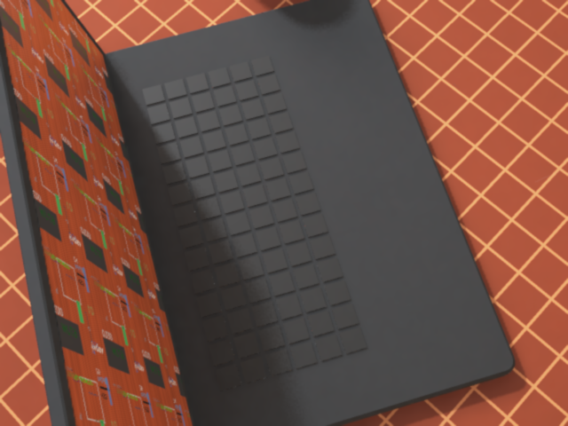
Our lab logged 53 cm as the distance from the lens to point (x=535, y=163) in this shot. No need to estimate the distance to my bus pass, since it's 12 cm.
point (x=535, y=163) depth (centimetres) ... 53
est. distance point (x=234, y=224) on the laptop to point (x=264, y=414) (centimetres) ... 12
